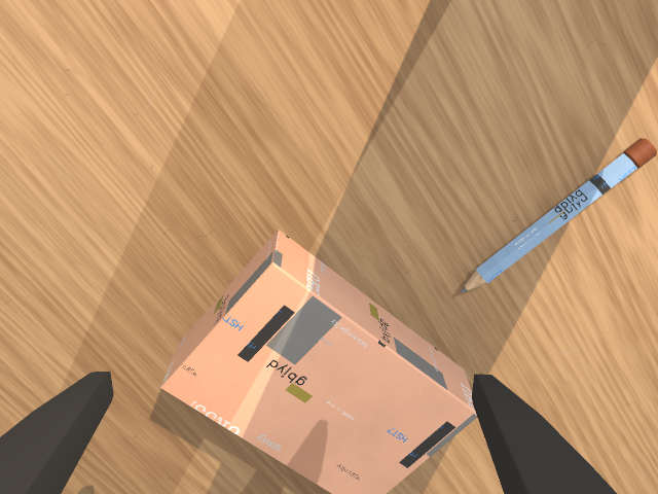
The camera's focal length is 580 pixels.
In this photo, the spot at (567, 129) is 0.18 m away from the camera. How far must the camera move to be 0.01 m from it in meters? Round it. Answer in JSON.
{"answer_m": 0.17}
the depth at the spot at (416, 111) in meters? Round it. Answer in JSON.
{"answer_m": 0.18}
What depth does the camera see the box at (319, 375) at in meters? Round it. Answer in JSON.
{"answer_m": 0.18}
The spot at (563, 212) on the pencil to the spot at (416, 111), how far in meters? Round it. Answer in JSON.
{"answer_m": 0.06}
